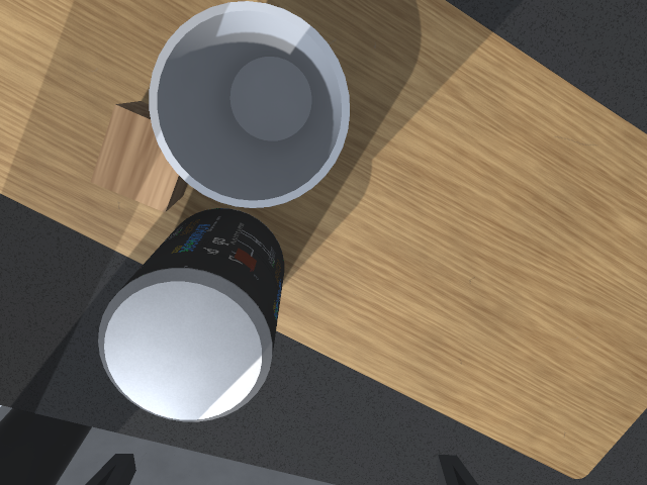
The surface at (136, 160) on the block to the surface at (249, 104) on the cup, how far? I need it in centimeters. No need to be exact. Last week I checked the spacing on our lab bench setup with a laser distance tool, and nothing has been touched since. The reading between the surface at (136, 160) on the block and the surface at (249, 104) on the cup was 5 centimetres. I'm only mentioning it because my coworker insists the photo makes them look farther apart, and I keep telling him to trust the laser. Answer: 5
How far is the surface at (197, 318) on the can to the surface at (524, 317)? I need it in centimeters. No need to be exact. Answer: 16
